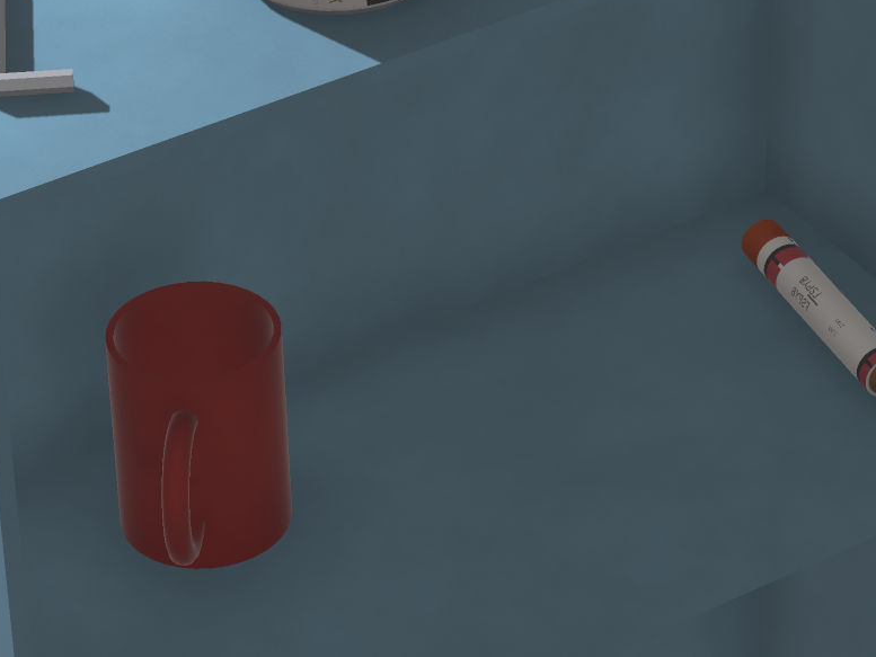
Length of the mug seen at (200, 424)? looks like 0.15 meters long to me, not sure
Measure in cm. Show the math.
Depth: about 173.5 cm
Edges: (189, 281), (210, 567)
Size in pixels = sqrt((210 - 189)^2 + (567 - 281)^2) = 287 px
Focal length: about 4600 px
Real size = depth * size in pixels / focal length = 173.5 * 287 / 4600 = 10.8 cm
